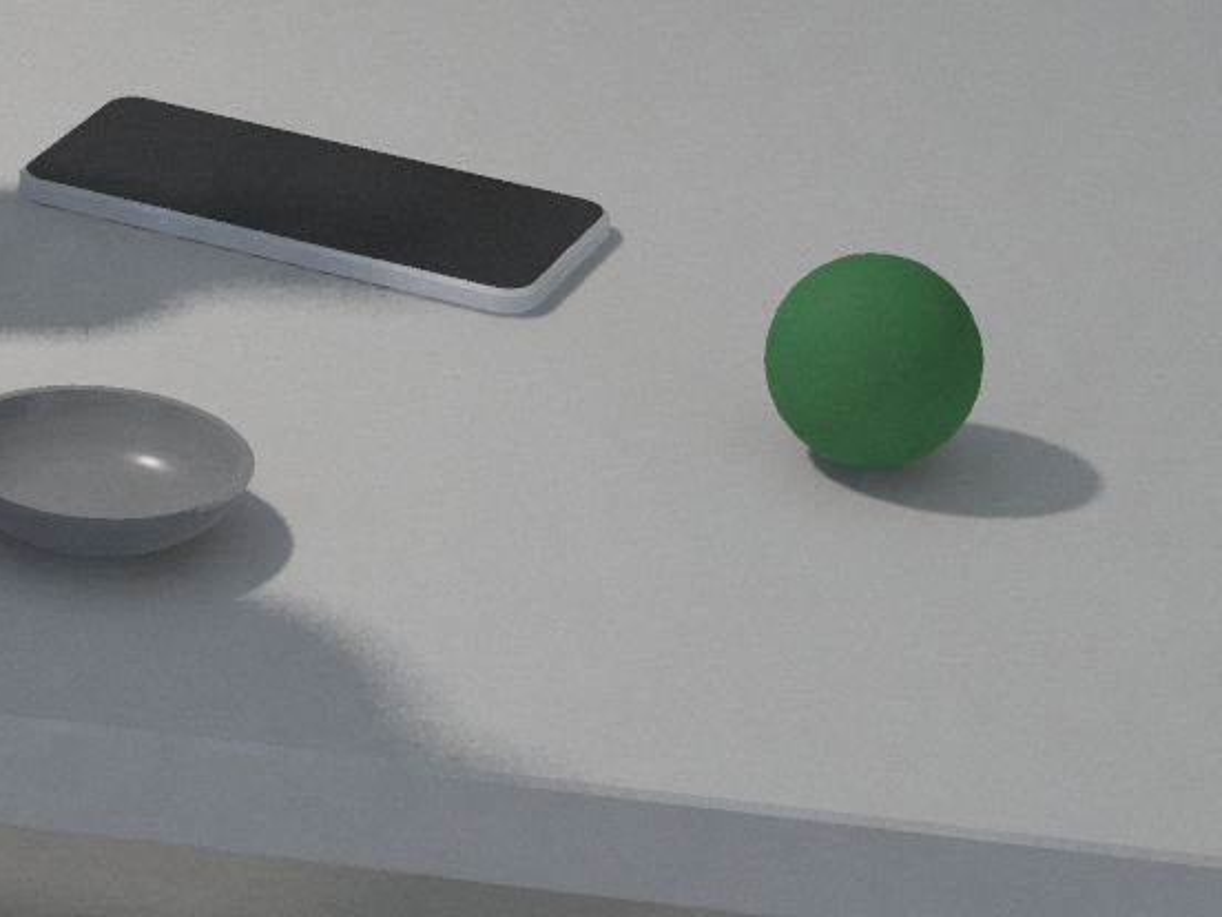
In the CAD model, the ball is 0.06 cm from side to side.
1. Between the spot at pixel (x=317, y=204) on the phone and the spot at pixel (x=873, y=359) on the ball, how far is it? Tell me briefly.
Approximately 0.21 metres.
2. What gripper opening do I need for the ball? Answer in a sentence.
I think there's been a mix-up: it looks like 0.06 metres, not 0.06 cm.
